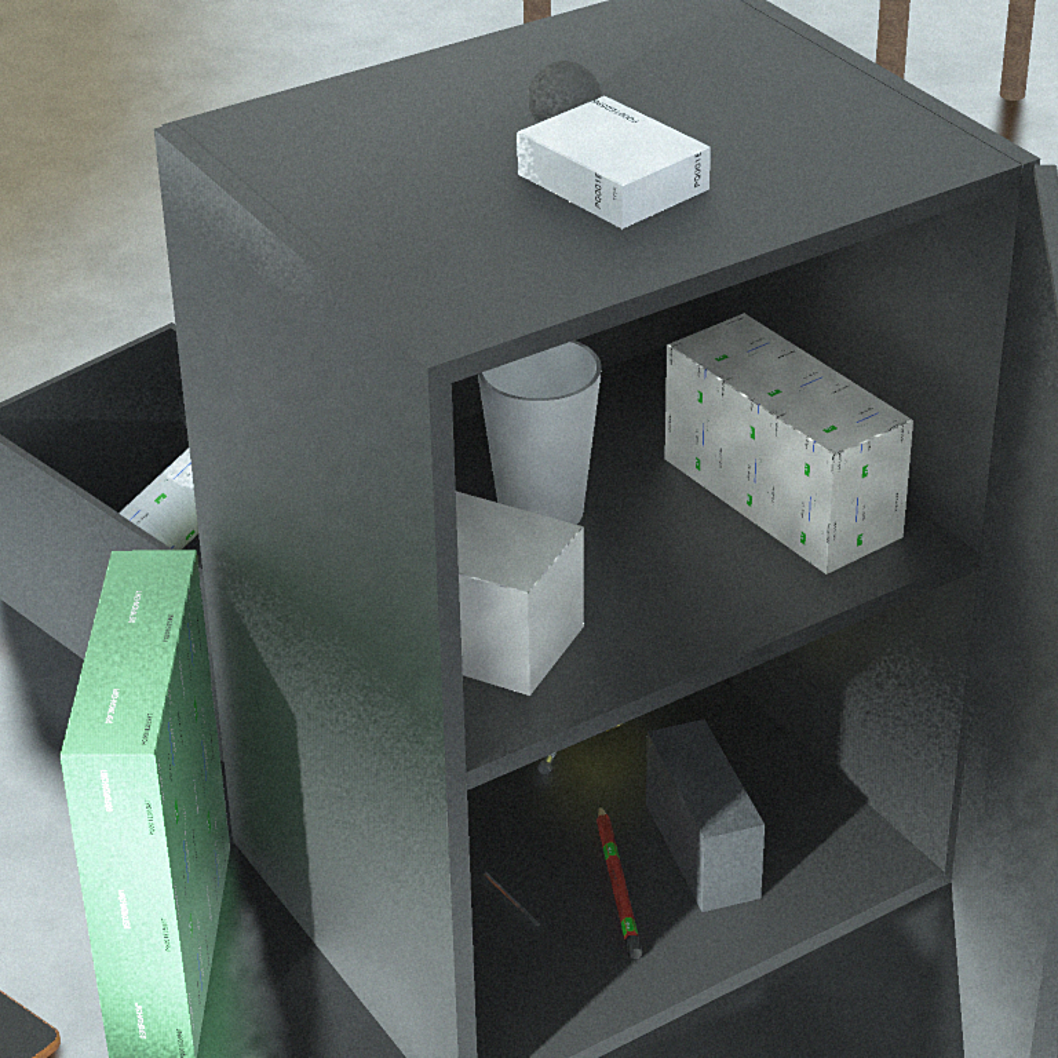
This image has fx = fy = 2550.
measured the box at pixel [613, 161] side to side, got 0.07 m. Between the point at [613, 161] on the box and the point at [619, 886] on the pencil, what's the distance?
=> 0.42 m
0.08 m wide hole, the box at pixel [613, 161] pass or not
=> Yes
